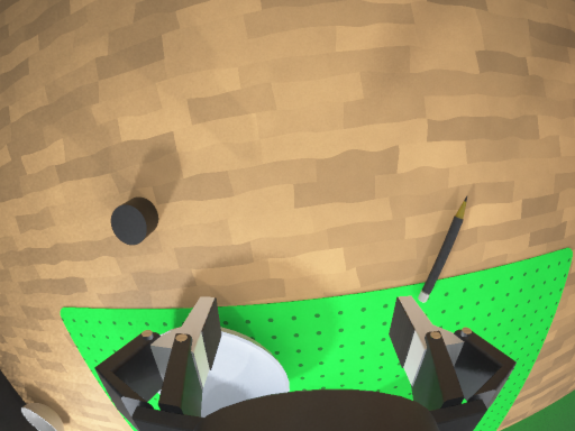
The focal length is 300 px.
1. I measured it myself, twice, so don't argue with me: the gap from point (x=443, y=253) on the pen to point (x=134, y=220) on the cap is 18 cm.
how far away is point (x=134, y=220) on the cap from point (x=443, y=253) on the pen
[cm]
18 cm
